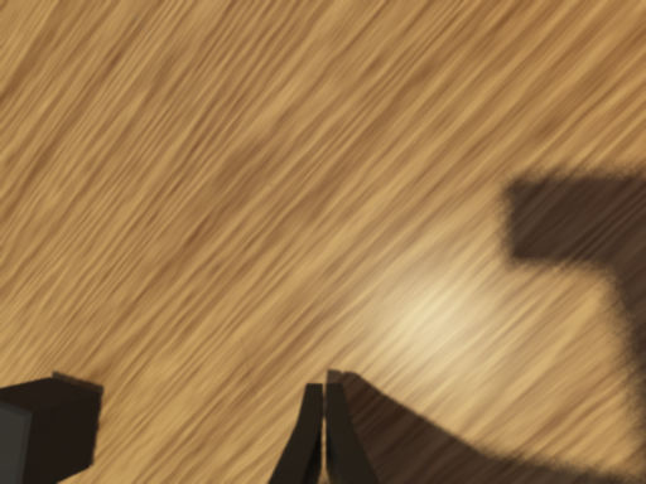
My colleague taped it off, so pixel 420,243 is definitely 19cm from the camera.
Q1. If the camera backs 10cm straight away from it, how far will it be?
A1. 29cm

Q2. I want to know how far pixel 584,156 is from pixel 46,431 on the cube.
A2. 28.7cm

